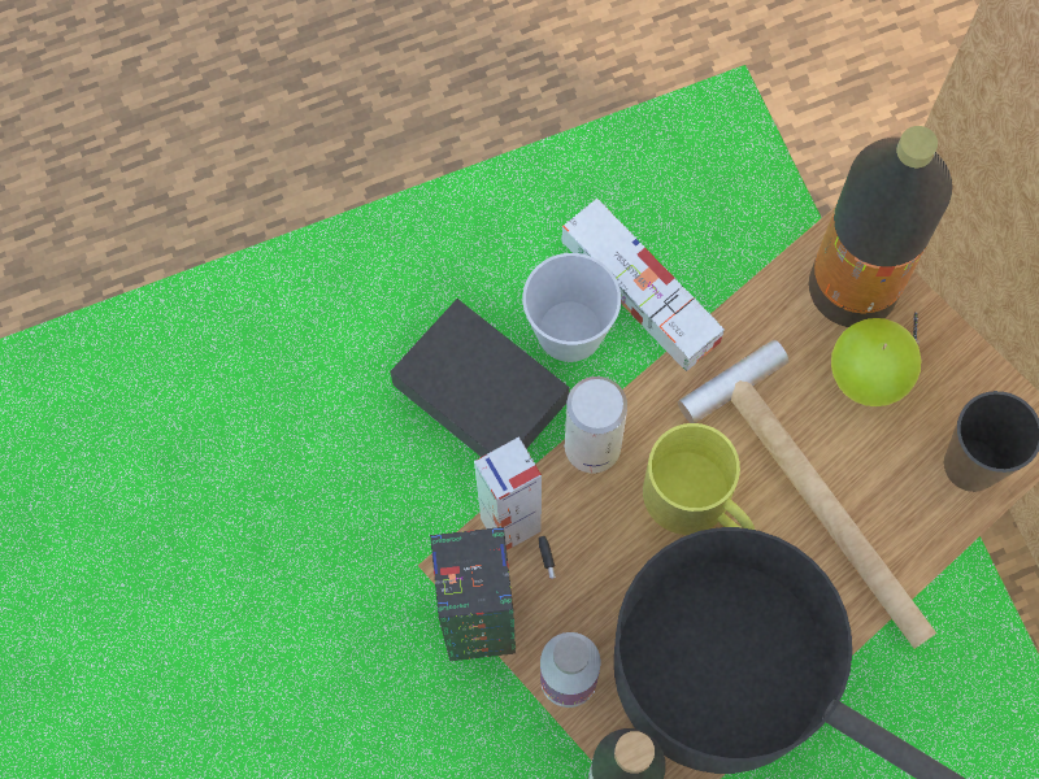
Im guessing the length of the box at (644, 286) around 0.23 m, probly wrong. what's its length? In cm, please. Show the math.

Distance ~ 170.3 cm
Opposite edges: (577, 216), (707, 352)
Size in the image = sqrt((707 - 577)**2 + (352 - 216)**2) = 188 px
Focal length ~ 1800 px
Physical size = distance * size in the image / focal length = 170.3 * 188 / 1800 = 17.8 cm
